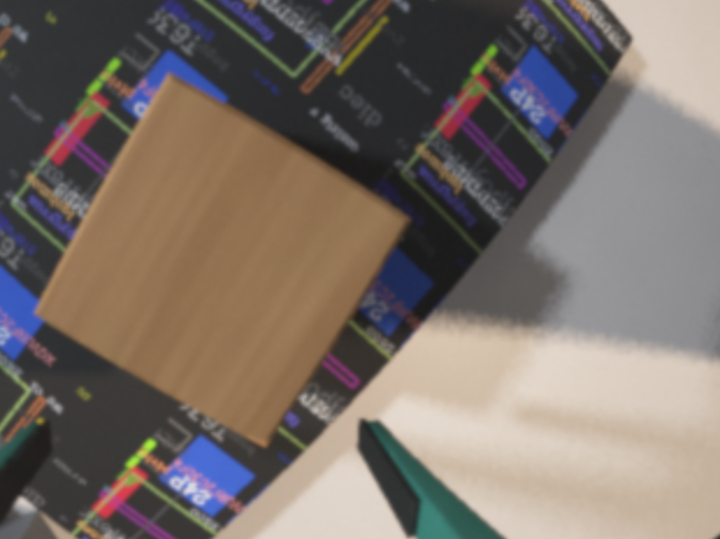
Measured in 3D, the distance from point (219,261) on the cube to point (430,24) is 3.9 inches.
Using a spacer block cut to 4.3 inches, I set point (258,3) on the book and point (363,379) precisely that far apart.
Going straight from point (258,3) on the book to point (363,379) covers 4.3 inches.
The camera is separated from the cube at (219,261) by 3.6 inches.
